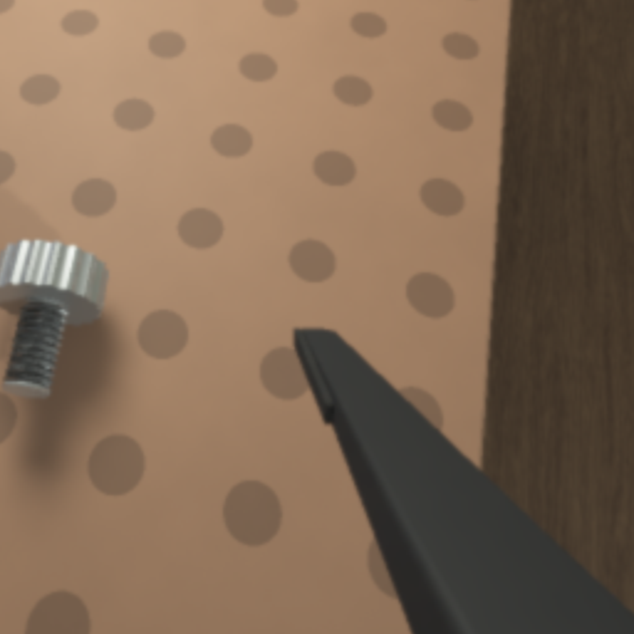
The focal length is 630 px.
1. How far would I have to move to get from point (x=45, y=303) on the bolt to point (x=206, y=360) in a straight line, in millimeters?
Around 76 millimeters, point to point.
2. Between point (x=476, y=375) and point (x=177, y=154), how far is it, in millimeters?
About 179 millimeters.
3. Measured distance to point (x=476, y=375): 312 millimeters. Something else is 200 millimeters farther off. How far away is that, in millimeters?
That would be 512 millimeters.
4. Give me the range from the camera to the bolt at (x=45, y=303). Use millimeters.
Depth: 250 millimeters.
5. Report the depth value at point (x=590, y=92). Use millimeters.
The camera is 1481 millimeters from point (x=590, y=92).
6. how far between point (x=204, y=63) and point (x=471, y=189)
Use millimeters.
I get 166 millimeters.
